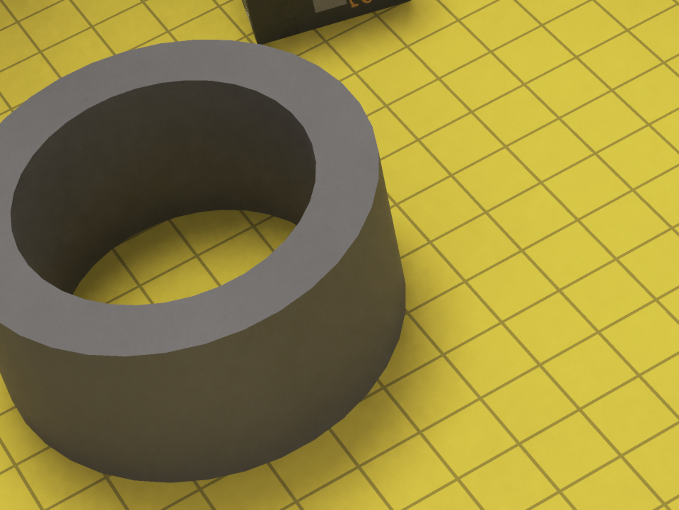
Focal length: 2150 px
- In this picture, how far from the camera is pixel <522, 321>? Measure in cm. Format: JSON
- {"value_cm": 54.1}
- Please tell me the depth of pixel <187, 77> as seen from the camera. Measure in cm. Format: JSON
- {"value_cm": 55}
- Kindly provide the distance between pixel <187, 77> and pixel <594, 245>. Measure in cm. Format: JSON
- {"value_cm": 11.3}
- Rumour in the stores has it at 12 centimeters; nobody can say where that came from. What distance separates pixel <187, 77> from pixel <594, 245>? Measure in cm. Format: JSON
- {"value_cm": 11.3}
